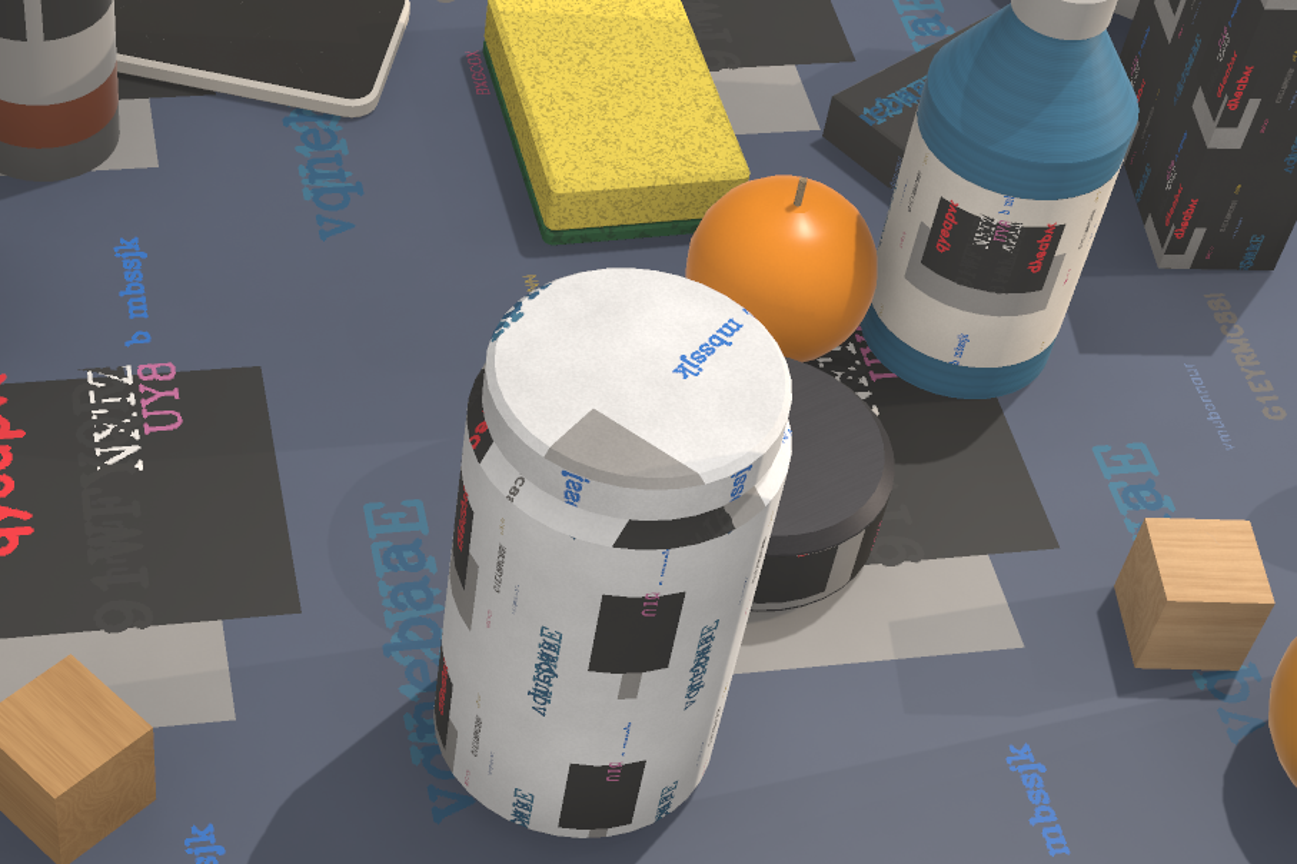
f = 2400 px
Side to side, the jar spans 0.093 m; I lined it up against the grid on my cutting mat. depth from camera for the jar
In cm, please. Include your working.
Real size: about 9.3 cm (from the question)
Opposite edges: (457, 513), (754, 592)
Size in the image = sqrt((754 - 457)^2 + (592 - 513)^2) = 307 px
Distance = focal length * real size / size in the image = 2400 * 9.3 / 307 = 72.7 cm
